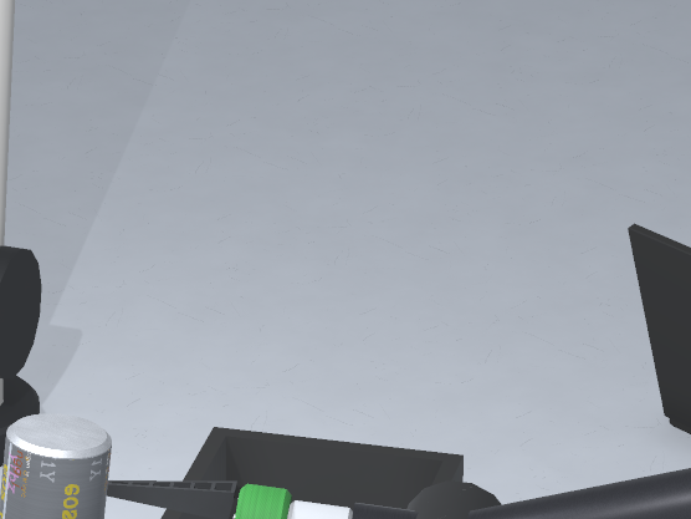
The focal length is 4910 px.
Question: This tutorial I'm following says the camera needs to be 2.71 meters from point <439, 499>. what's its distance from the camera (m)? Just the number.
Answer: 3.43

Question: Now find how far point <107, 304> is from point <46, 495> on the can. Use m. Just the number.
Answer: 0.94

